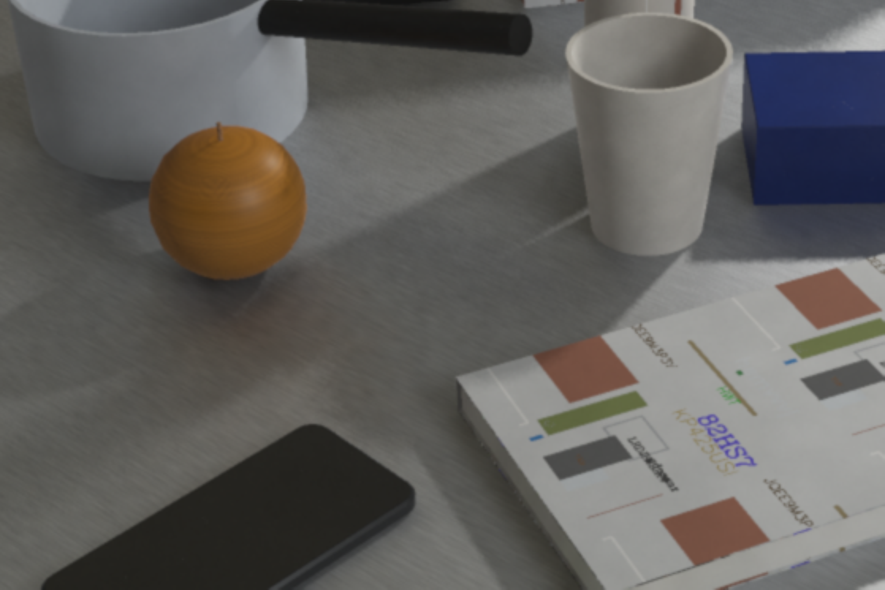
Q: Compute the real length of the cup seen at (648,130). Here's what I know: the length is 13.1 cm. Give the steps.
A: Physical size ~ 13.1 cm (given)
So the length is 13.1 cm.
